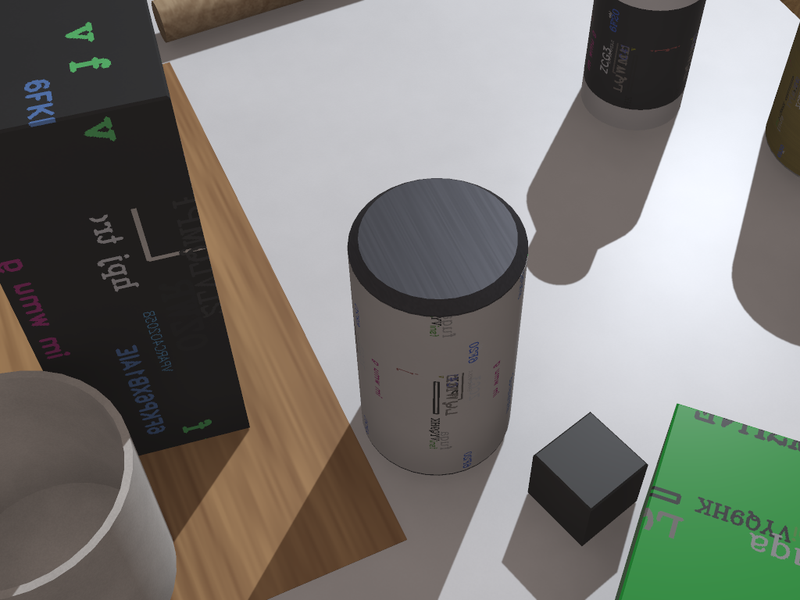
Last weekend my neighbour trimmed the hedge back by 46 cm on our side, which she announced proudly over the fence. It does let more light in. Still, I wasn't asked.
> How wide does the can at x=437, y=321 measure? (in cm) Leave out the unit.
6.3
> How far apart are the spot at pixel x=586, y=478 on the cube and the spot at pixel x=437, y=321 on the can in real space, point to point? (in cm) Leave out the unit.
10.3
